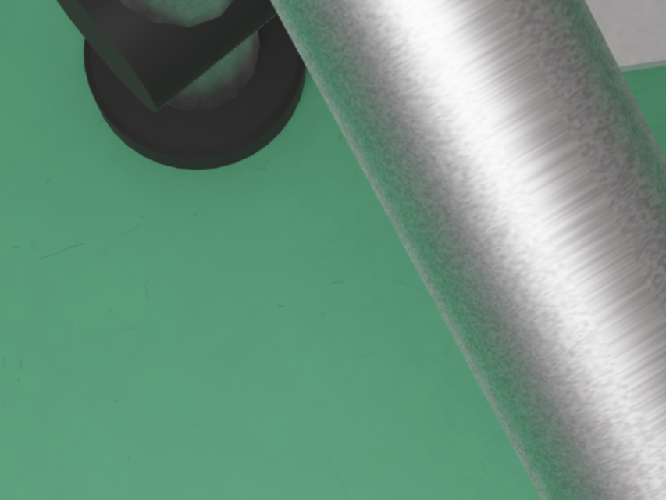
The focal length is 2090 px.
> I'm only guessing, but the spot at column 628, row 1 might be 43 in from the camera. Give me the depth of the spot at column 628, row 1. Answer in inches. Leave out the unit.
45.2
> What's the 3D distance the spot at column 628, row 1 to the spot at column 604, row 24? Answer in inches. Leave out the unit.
0.7
